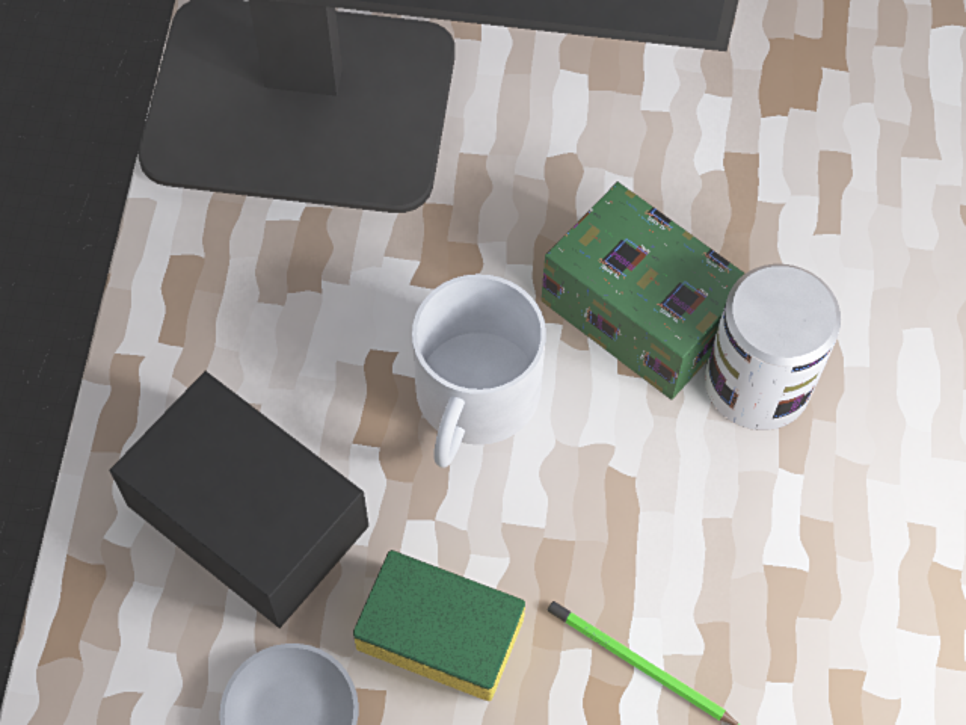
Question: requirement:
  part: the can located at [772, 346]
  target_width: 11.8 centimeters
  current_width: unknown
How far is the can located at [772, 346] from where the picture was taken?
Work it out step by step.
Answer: Actual size ≈ 7.1 cm
Edges: (718, 329), (824, 365)
Size in pixels = sqrt((824 - 718)^2 + (365 - 329)^2) = 112 px
Focal length ≈ 1670 px
Depth = focal length * actual size / size in pixels = 1670 * 7.1 / 112 = 105.9 cm
